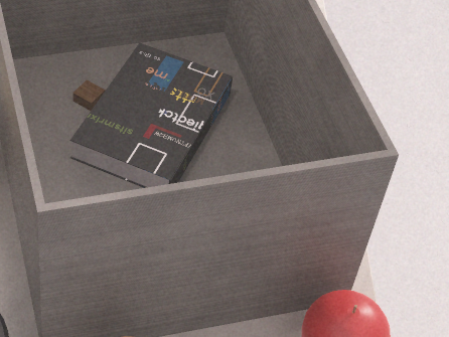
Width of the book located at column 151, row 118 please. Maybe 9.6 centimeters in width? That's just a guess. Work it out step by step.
Depth ~ 112.8 cm
Edges: (106, 90), (199, 145)
Size in the image = sqrt((199 - 106)**2 + (145 - 90)**2) = 108 px
Focal length ~ 1030 px
Physical size = depth * size in the image / focal length = 112.8 * 108 / 1030 = 11.8 cm
